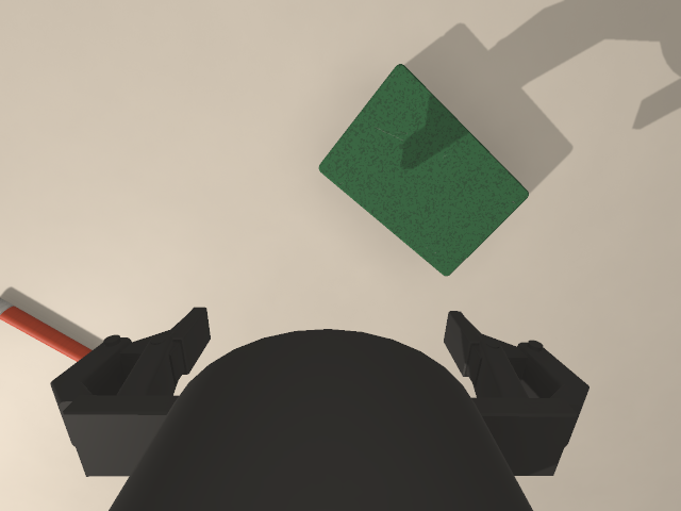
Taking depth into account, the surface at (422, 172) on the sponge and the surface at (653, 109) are 167 mm apart.
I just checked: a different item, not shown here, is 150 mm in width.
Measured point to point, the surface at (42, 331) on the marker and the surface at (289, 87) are 261 mm apart.
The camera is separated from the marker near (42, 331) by 238 mm.
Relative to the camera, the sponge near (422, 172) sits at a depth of 184 mm.
